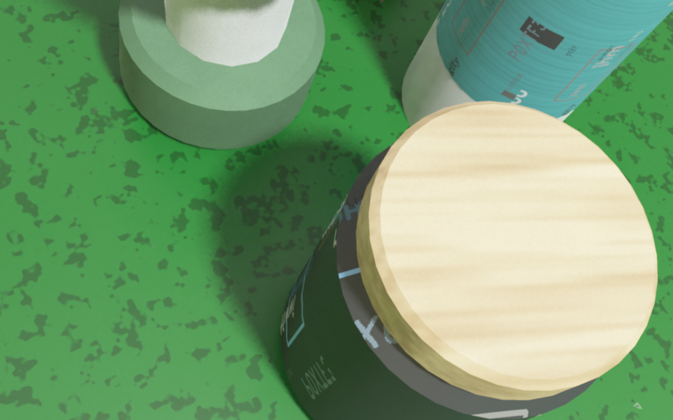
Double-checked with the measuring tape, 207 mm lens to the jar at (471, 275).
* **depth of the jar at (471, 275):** 207 mm
